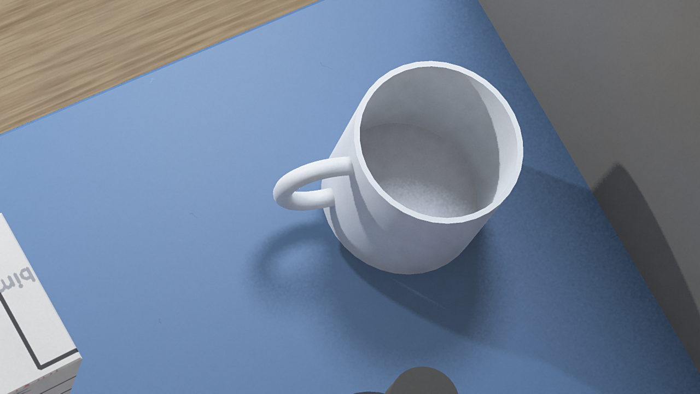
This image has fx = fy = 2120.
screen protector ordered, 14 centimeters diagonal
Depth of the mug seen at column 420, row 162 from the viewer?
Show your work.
True span ≈ 11.9 cm
Opposite edges: (342, 244), (495, 89)
Span in the image = √((495 − 342)² + (244 − 89)²) = 218 px
Distance = focal length × true span / span in the image = 2120 × 11.9 / 218 = 115.7 cm
